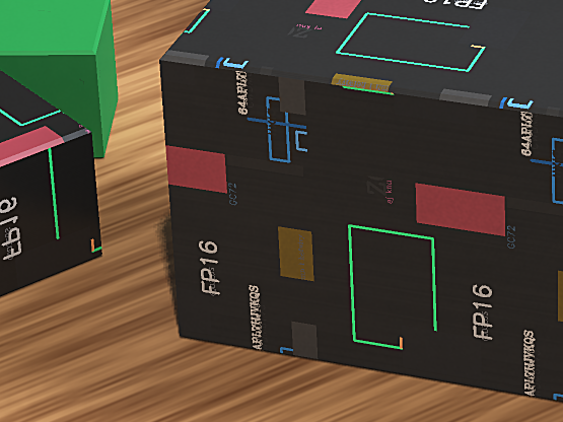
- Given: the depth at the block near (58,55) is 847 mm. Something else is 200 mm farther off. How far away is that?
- 1047 mm
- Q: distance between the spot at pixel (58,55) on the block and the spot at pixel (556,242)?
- 166 mm
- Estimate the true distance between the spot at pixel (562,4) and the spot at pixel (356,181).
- 63 mm
